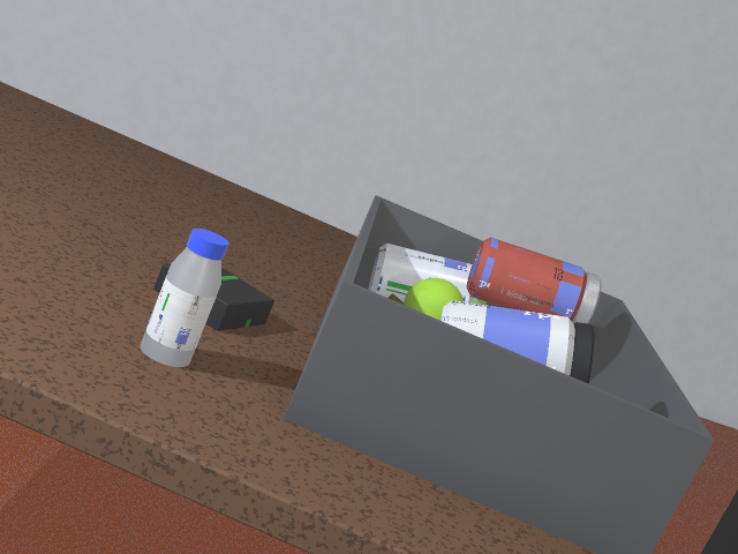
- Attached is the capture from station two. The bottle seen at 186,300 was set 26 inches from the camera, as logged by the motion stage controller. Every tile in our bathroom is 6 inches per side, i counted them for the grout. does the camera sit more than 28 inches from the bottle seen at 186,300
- no
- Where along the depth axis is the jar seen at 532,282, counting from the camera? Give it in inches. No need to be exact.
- 34 inches
